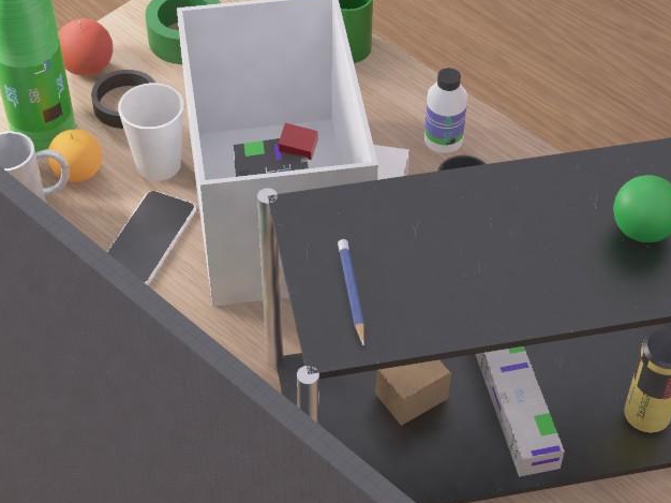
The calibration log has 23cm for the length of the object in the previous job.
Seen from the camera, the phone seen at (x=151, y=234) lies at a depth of 181.6cm.
